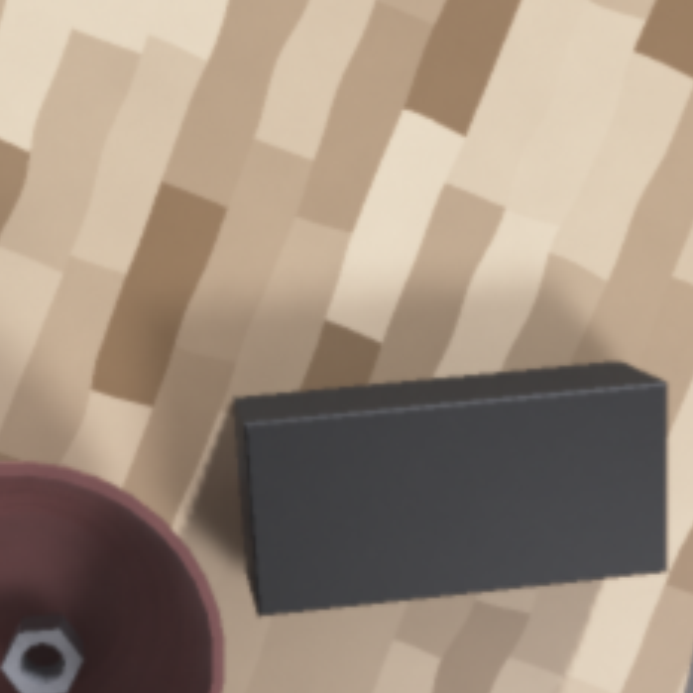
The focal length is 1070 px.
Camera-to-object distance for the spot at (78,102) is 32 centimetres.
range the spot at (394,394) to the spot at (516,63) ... 11 centimetres.
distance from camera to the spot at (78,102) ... 32 centimetres.
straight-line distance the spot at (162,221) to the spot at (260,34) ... 7 centimetres.
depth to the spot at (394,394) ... 34 centimetres.
